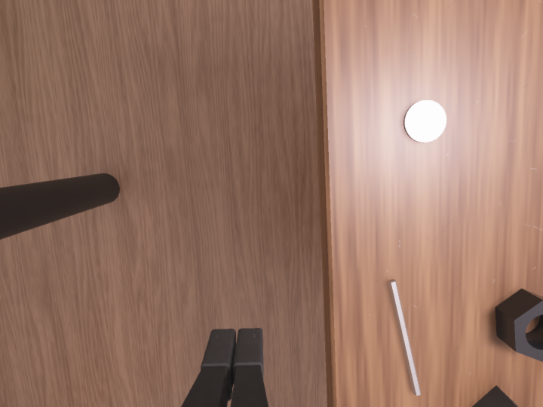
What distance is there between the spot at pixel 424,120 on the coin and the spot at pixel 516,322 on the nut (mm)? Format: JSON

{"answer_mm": 120}

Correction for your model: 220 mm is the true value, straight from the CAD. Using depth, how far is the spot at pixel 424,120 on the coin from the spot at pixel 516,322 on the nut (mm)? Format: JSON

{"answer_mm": 220}

